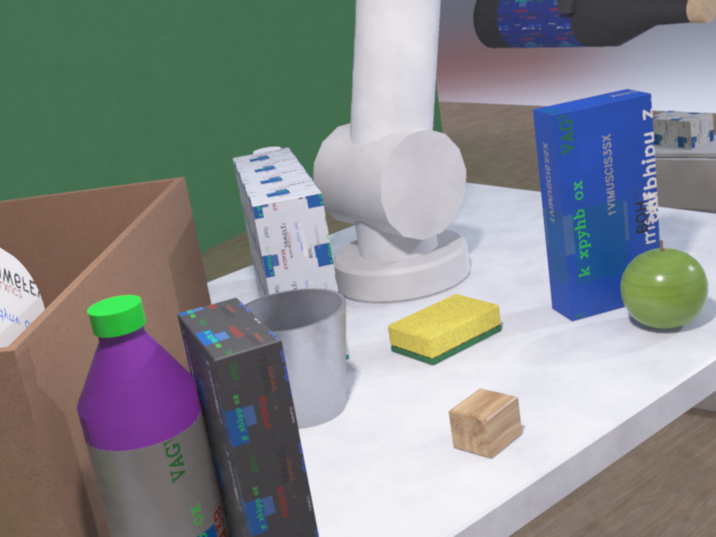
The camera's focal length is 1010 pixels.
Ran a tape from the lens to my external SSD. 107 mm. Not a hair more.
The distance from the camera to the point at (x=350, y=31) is 5169 mm.
